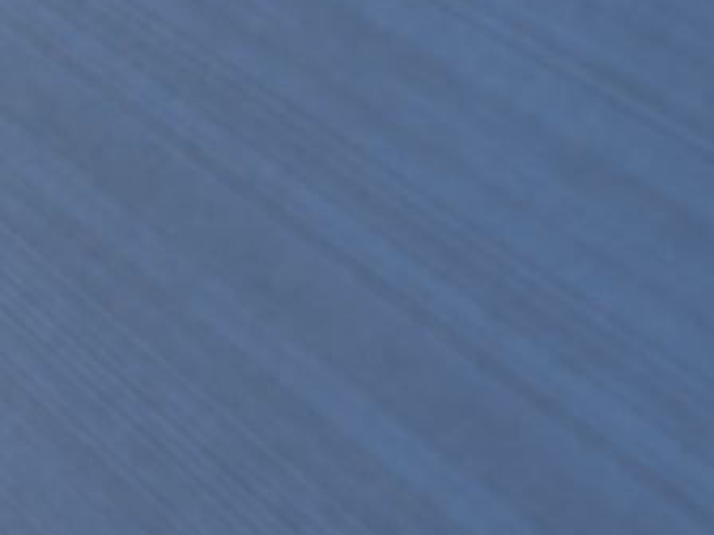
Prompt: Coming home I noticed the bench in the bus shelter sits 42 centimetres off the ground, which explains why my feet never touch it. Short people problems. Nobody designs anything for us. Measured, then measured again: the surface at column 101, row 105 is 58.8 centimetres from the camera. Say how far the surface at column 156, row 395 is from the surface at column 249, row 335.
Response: It comes to 2.8 centimetres.

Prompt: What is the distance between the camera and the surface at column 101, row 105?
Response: Depth: 58.8 centimetres.

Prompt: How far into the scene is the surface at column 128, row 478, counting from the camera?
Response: That's 58.1 centimetres.

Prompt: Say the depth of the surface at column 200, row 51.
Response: That's 55.8 centimetres.

